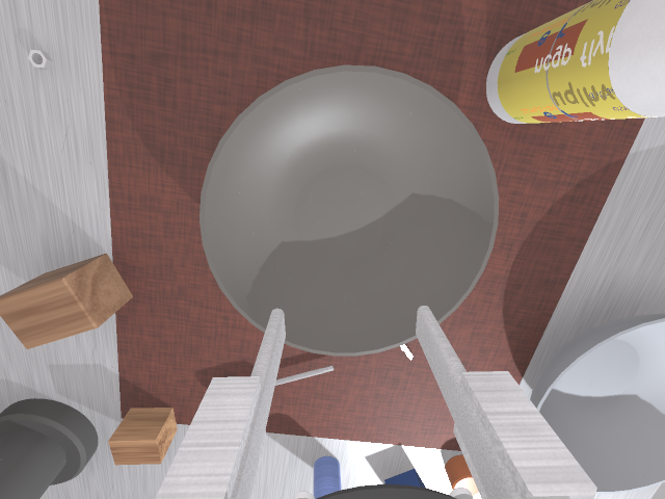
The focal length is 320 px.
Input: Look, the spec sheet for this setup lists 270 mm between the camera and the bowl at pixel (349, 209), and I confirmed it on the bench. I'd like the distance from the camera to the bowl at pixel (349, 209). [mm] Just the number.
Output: 270
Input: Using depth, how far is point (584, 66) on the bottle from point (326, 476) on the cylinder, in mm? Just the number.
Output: 414
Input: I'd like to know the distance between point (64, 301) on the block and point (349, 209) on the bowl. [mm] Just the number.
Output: 228
